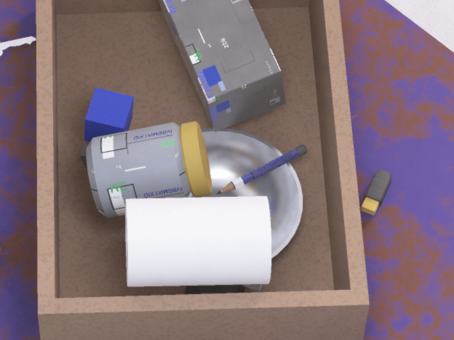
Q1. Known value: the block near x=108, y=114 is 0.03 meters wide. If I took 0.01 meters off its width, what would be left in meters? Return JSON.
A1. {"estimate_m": 0.02}

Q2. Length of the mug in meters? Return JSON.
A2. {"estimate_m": 0.09}

